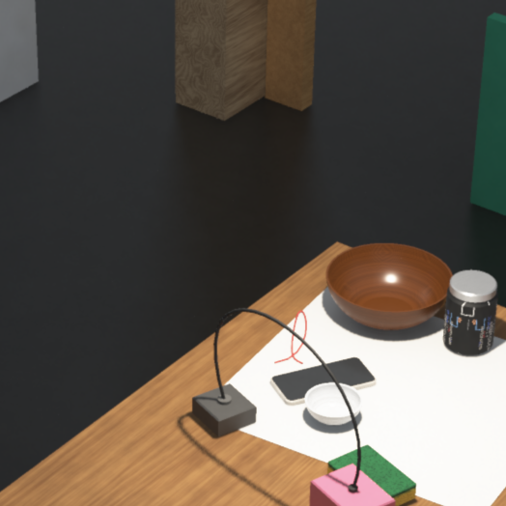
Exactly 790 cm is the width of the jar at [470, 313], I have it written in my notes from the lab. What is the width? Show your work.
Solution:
790 cm can't be right, so I'll go by the picture.
Distance from the camera ≈ 306.8 cm
Edge pixels: (445, 310), (496, 315)
Span in the image = sqrt((496 - 445)^2 + (315 - 310)^2) = 51 px
Focal length ≈ 2080 px
Actual span = distance from the camera * span in the image / focal length = 306.8 * 51 / 2080 = 7.5 cm
